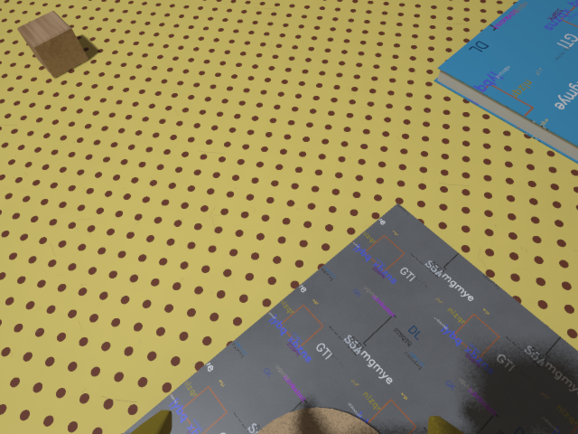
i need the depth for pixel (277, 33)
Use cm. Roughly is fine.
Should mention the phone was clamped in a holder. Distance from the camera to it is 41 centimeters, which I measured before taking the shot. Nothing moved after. 41 centimeters
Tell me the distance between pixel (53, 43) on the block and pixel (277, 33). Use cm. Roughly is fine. about 20 centimeters
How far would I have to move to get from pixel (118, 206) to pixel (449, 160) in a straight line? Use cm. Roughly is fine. about 25 centimeters
